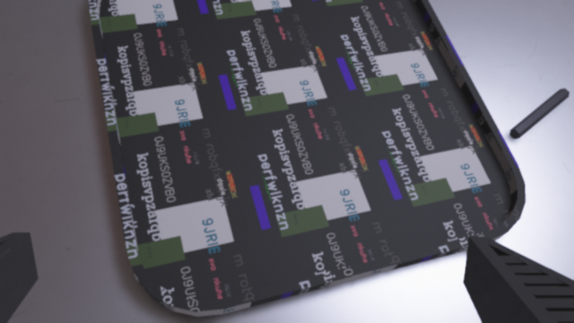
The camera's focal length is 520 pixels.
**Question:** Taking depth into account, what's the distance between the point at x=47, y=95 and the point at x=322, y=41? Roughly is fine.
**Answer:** ~21 cm.

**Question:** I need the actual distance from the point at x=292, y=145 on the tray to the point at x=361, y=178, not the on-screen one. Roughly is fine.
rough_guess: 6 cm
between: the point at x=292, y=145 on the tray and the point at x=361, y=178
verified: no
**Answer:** ~5 cm.

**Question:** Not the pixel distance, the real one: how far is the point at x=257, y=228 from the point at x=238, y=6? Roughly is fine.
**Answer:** ~20 cm.

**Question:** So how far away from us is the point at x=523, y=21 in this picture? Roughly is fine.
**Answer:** ~48 cm.

